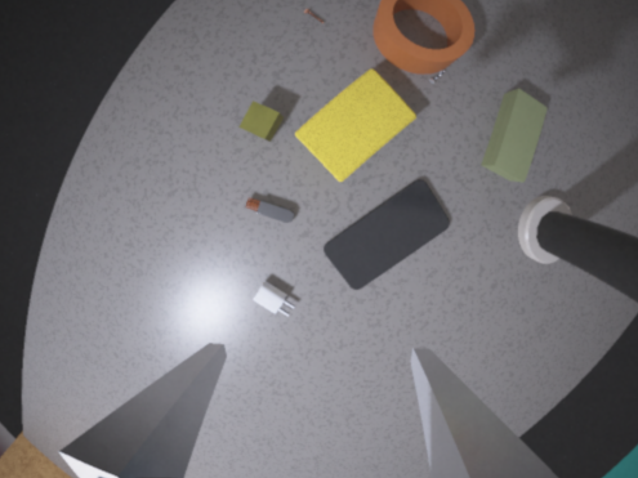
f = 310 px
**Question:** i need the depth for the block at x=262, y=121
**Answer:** 0.3 m

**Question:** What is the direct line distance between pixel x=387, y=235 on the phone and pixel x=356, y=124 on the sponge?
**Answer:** 0.13 m

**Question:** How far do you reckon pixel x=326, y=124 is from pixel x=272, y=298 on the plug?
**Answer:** 0.2 m

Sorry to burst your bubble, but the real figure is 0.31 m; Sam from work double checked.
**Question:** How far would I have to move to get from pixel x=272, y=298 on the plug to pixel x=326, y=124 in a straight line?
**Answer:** 0.31 m

